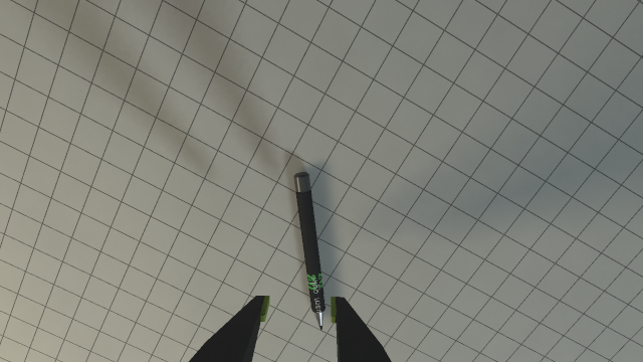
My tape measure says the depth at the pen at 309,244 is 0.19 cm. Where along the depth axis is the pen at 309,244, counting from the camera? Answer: It looks closer to 19 cm, so I'd double-check that 0.19 cm.
